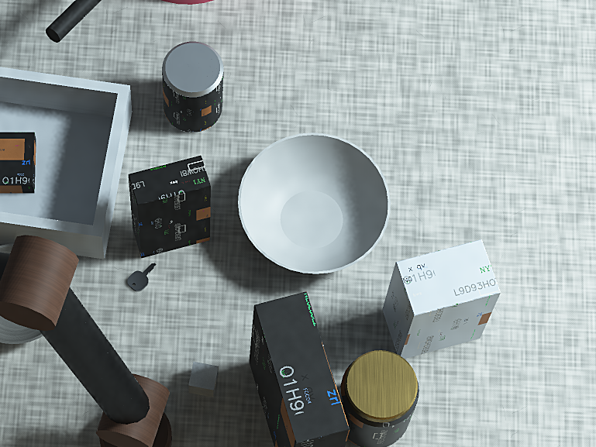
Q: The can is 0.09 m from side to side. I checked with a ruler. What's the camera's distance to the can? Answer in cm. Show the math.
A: Real size ≈ 9.0 cm, as given
Edge pixels: (163, 87), (222, 87)
Size in the image = 222 - 163 = 59 px
Focal length ≈ 1890 px
Depth = focal length · real size / size in the image = 1890 · 9.0 / 59 = 288.3 cm
